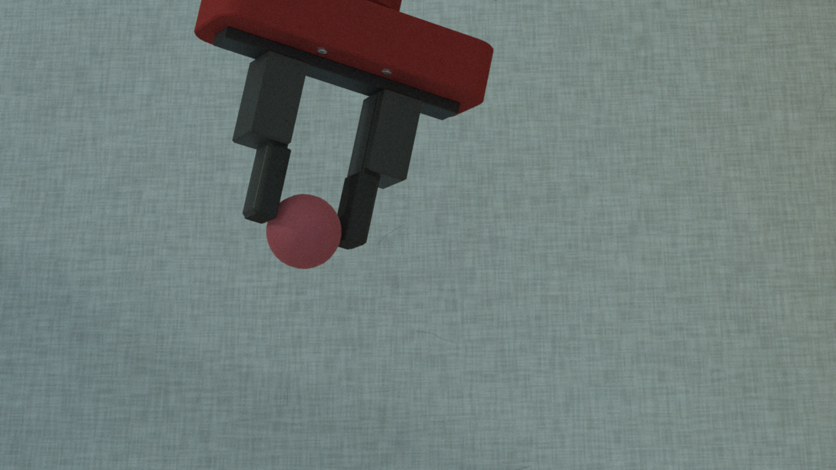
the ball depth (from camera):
43.1 inches.
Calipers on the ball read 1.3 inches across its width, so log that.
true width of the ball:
1.3 inches.
